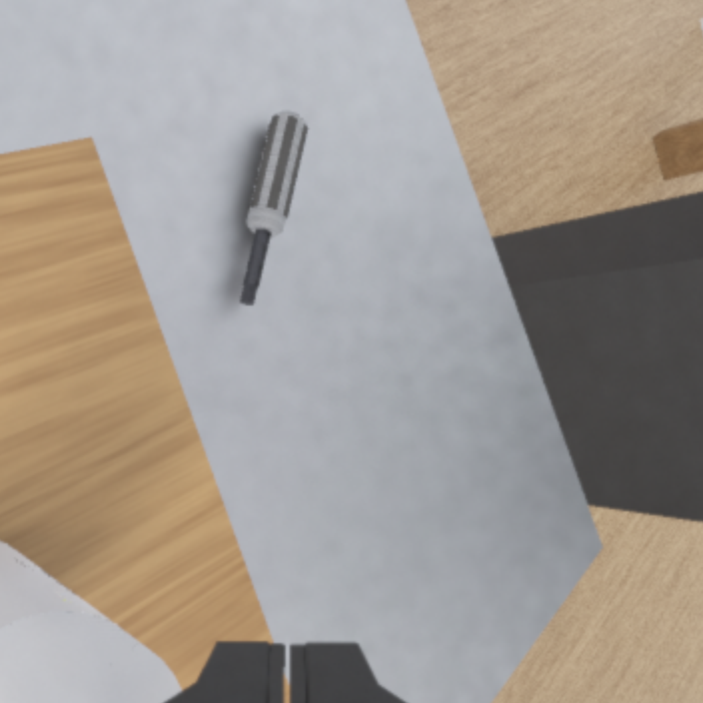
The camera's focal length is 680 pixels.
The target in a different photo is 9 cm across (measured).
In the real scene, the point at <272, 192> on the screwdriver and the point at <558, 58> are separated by 207 cm, point to point.
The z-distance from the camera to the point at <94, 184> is 32 cm.
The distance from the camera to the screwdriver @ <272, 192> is 37 cm.
